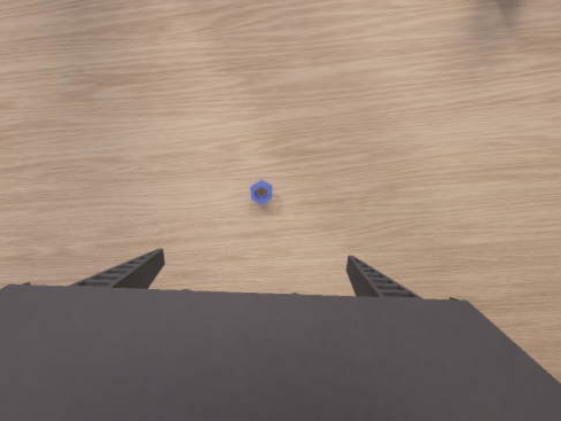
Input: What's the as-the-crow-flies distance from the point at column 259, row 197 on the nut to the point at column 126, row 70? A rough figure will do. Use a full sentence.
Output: Measured in 3D, the distance from the point at column 259, row 197 on the nut to the point at column 126, row 70 is 15 cm.
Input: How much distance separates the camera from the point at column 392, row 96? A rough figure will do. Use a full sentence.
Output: The point at column 392, row 96 has a depth from the camera of 20 cm.
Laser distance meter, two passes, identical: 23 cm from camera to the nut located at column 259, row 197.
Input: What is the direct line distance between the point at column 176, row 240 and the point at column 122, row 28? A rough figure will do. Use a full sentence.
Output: Taking depth into account, the point at column 176, row 240 and the point at column 122, row 28 are 19 cm apart.
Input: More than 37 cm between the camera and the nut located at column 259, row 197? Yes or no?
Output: no
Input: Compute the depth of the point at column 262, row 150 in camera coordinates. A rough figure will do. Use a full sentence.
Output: The z-distance from the camera to the point at column 262, row 150 is 22 cm.
